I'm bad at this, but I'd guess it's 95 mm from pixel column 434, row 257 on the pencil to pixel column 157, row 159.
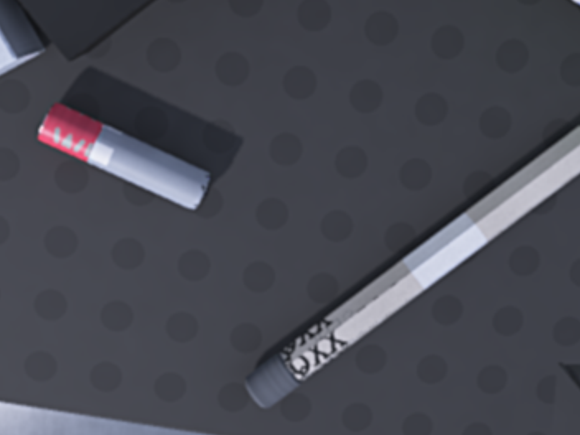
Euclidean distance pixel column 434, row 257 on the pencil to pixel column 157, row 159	78 mm
